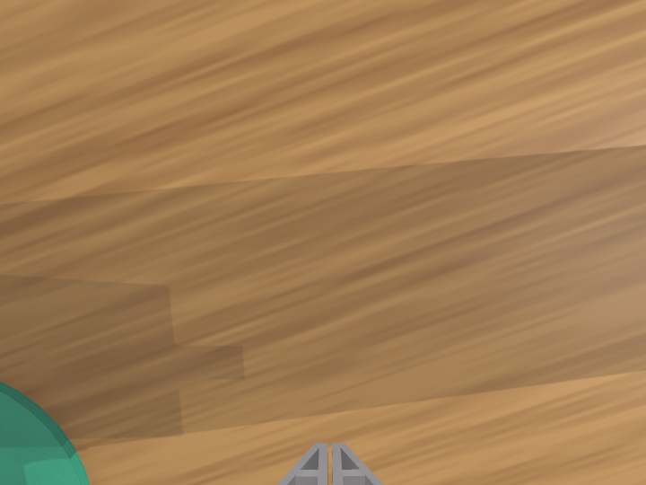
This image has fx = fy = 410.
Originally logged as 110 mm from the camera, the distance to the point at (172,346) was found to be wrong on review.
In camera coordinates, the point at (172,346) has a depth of 135 mm.
